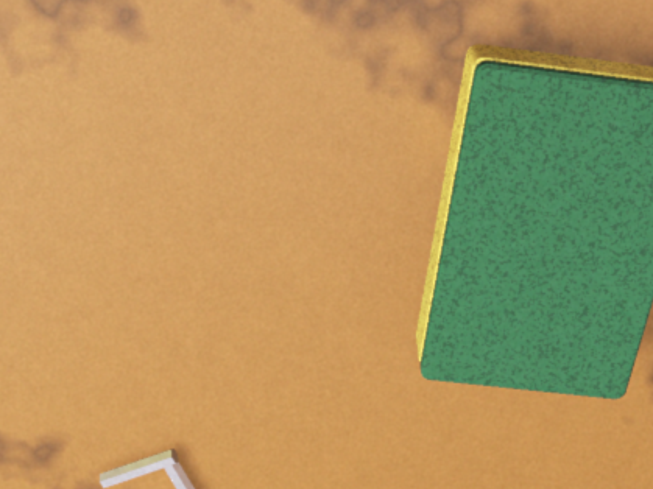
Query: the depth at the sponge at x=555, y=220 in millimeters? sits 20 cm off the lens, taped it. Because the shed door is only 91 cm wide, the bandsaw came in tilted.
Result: 200 mm
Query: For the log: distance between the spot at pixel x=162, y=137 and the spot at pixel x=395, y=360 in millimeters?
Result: around 78 mm
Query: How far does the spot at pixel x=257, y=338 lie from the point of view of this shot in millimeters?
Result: around 236 mm
